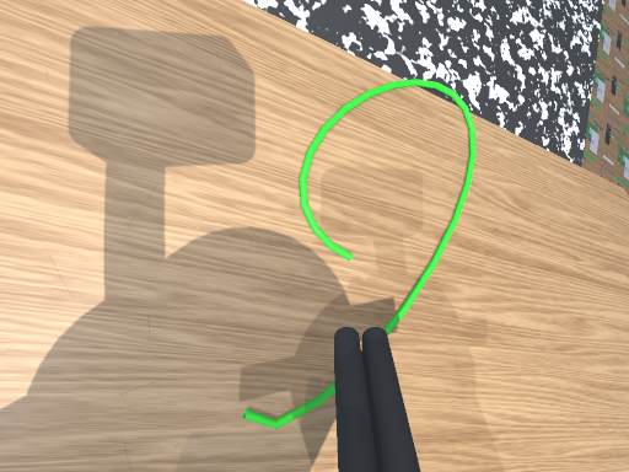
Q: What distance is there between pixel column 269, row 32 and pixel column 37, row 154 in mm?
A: About 112 millimeters.
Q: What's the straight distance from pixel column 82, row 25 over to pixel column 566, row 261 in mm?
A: About 308 millimeters.
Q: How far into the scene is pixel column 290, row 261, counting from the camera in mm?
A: About 151 millimeters.
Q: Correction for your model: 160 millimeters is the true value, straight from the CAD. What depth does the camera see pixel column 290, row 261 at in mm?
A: 160 millimeters.
